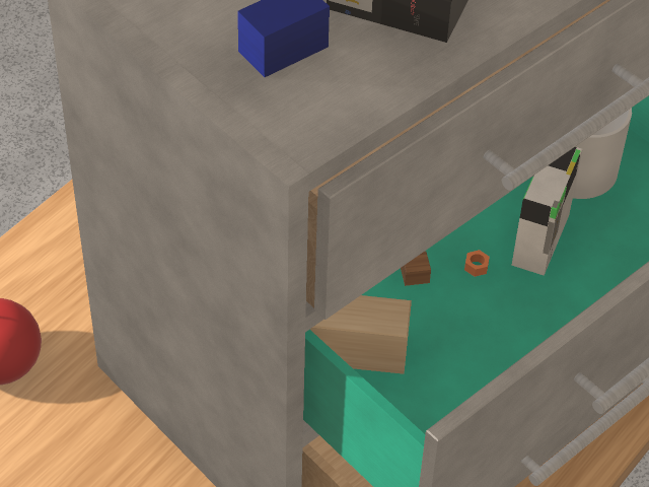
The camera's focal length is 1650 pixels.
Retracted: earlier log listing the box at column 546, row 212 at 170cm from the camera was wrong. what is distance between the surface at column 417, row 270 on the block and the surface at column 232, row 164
32.1cm.
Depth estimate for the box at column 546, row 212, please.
135.9cm.
